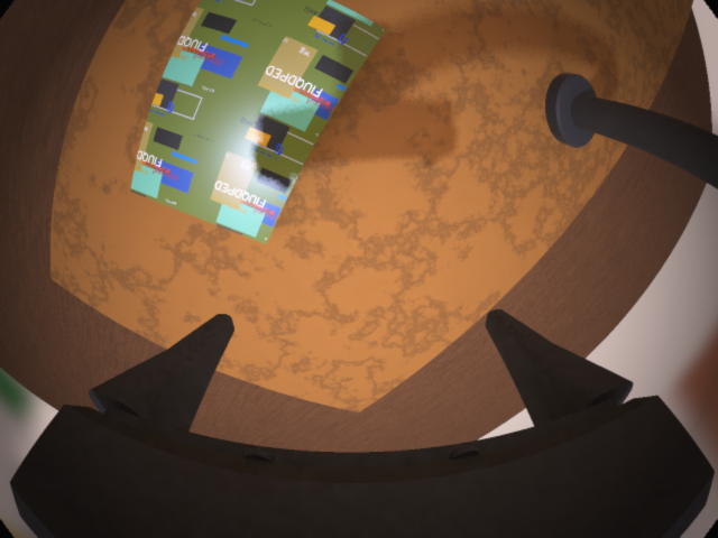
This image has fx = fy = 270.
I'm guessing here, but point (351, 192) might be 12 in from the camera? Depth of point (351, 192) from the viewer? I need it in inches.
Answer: 9 in
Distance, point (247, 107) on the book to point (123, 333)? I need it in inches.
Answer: 71 in
